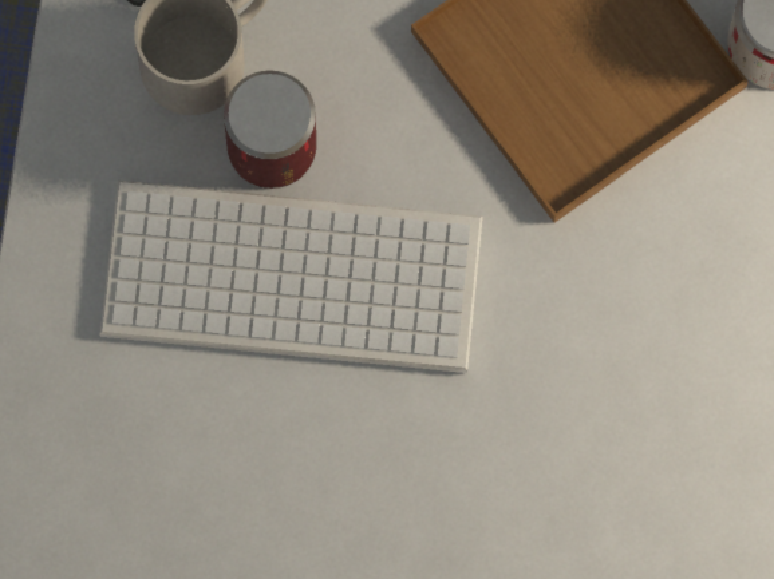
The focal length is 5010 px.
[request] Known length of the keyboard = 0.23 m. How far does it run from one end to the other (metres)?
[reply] 0.23 m
